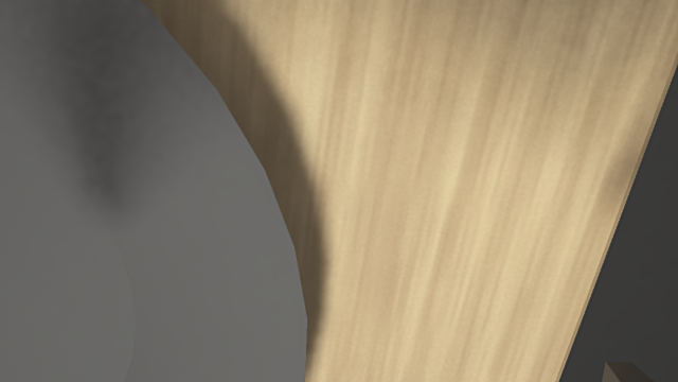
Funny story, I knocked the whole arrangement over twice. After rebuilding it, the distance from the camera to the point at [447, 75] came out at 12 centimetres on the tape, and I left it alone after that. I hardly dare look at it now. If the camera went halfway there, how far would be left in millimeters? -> Going by the figure you gave, it's 60 mm.
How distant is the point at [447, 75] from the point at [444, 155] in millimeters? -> I get 18 mm.
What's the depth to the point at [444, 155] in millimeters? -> That's 127 mm.
